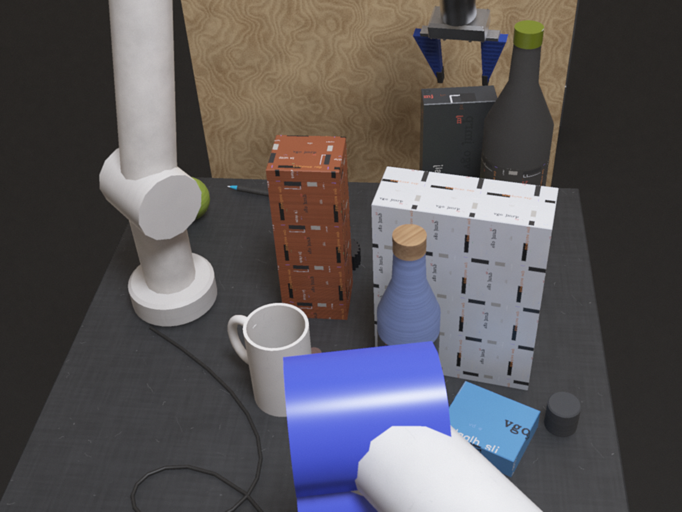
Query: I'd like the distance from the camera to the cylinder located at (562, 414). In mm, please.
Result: 849 millimeters
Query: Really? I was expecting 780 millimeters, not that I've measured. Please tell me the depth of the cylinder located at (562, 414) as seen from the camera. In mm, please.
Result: 849 millimeters
